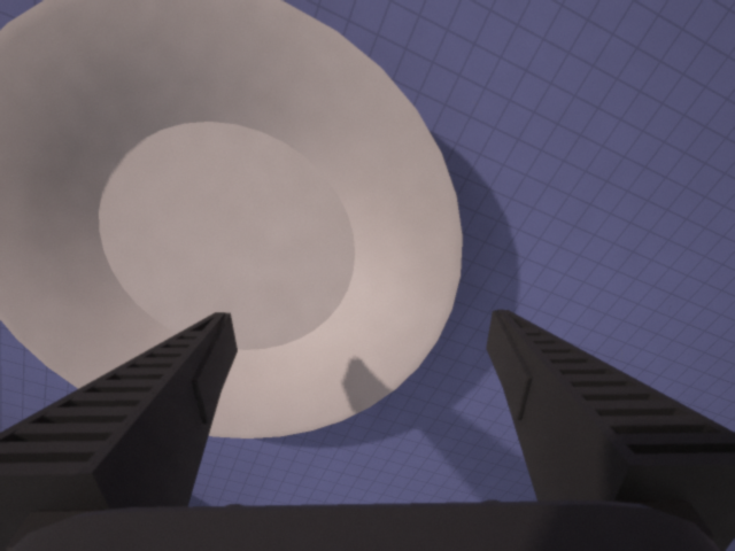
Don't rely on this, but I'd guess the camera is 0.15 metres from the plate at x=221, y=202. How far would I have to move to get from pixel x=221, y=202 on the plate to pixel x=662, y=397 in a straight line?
0.125 metres
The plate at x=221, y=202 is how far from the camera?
0.133 metres
